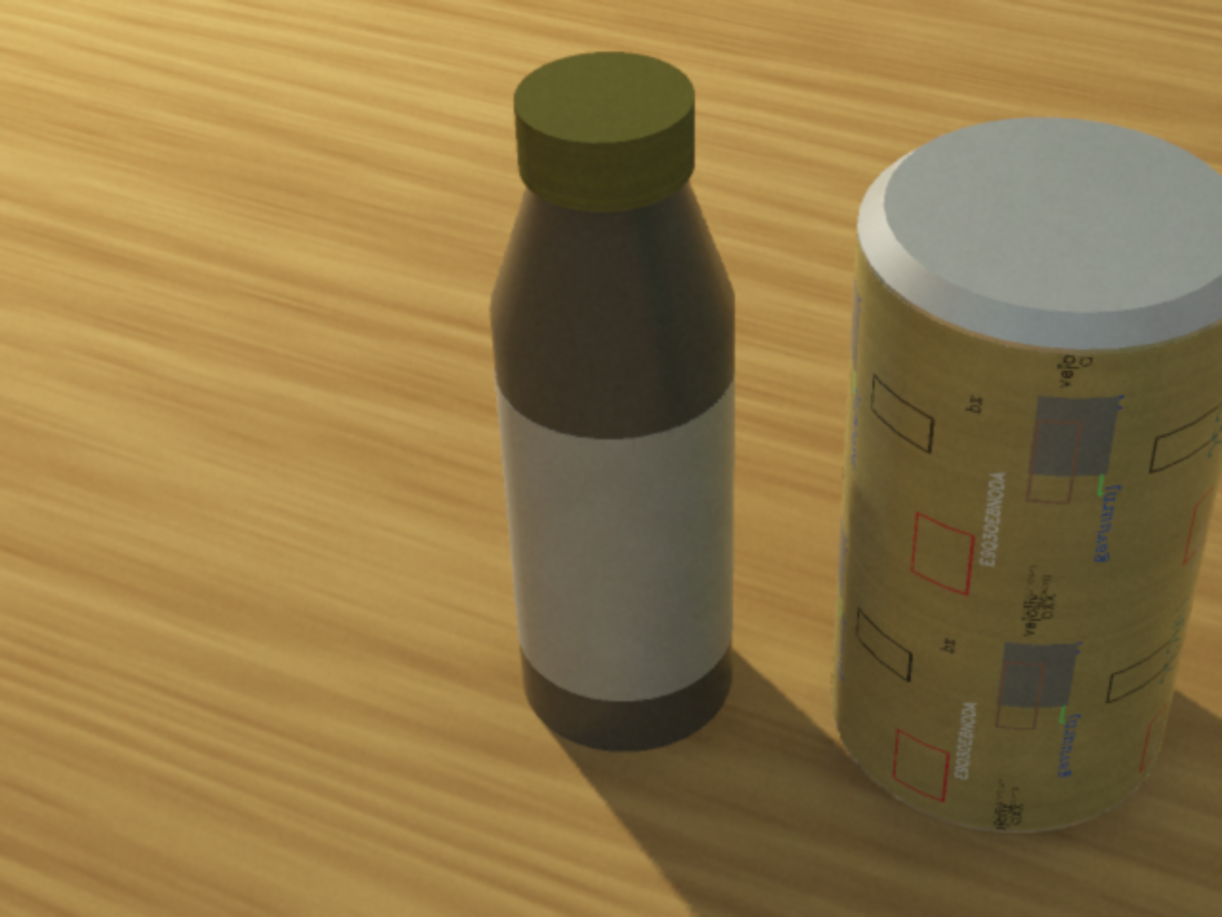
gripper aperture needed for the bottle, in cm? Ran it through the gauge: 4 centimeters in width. 4 centimeters.
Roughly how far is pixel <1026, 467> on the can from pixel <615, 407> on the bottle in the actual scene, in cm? 7 centimeters.
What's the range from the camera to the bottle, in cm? 32 centimeters.
